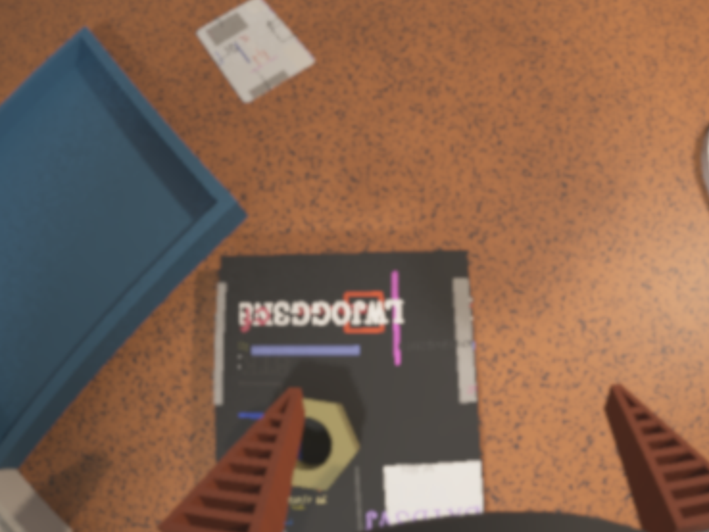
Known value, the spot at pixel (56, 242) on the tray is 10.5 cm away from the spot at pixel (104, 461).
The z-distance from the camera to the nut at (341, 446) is 15.5 cm.
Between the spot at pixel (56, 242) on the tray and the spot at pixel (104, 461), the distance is 10.5 cm.
